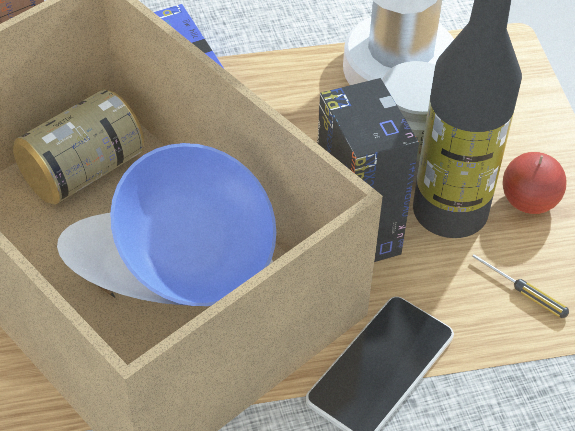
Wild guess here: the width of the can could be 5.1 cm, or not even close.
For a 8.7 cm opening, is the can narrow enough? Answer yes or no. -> yes
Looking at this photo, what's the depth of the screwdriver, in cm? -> The screwdriver sits 105.4 cm from the camera.
